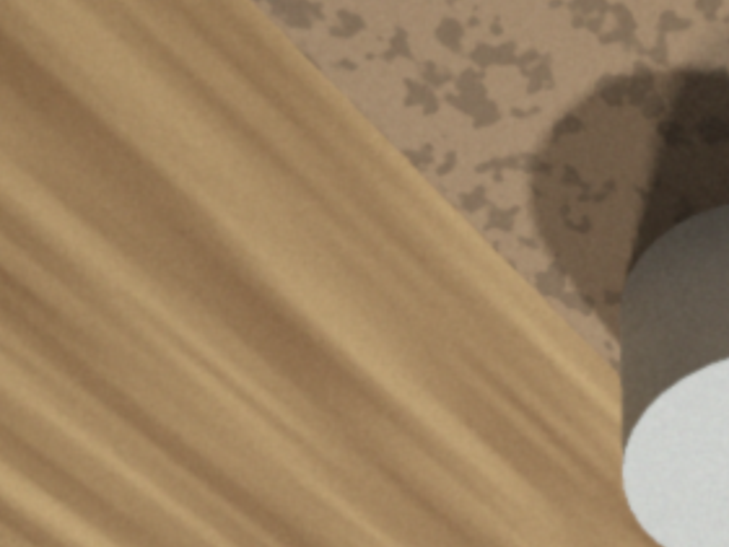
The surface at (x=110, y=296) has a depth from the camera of 8 inches.
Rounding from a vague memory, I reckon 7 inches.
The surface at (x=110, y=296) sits 8 inches from the camera.
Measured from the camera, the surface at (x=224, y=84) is 7 inches away.
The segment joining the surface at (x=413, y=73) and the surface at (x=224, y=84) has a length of 2 inches.
